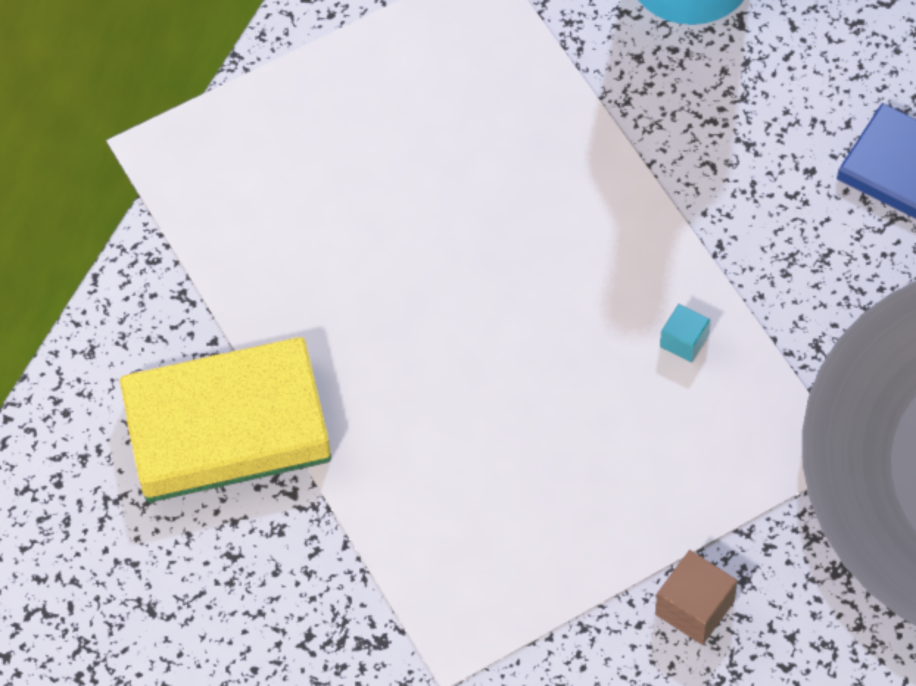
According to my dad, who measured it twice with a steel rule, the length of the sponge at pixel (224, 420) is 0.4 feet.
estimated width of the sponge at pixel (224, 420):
0.3 feet
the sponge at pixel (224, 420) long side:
0.4 feet
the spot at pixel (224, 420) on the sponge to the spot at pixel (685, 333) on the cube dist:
1 foot
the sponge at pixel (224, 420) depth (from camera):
5.7 feet
